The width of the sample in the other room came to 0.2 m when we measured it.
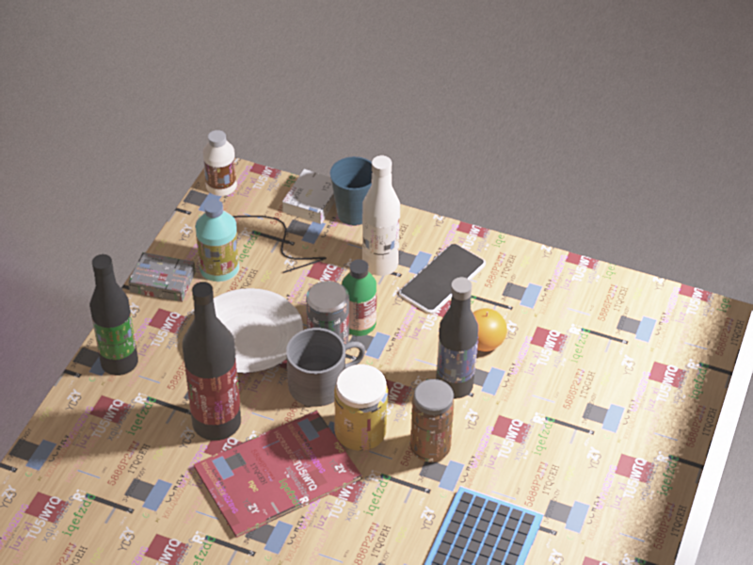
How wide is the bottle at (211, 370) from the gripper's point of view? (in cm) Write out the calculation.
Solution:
Depth ≈ 222.4 cm
Edges: (185, 364), (235, 357)
Size in the image = √((235 − 185)² + (364 − 357)²) = 50 px
Focal length ≈ 1540 px
Real size = depth × size in the image / focal length = 222.4 × 50 / 1540 = 7.2 cm
